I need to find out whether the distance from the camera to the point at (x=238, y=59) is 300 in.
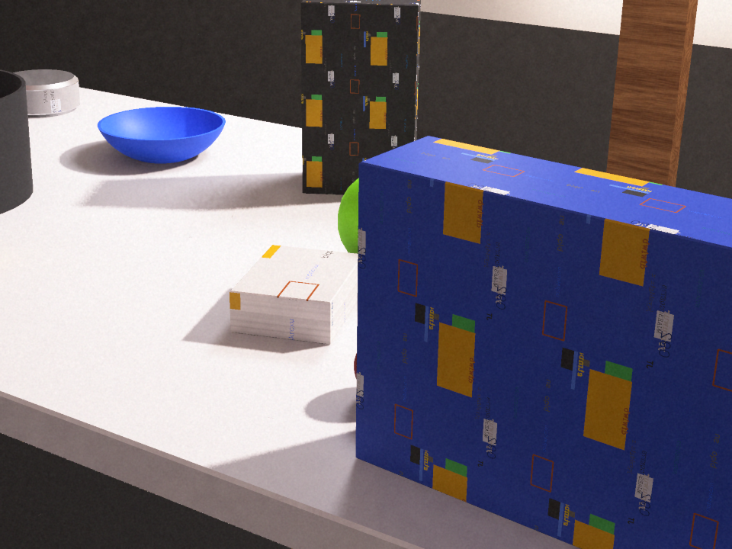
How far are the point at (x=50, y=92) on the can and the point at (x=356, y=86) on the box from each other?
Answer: about 16 in
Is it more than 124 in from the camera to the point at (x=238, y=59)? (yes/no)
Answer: yes
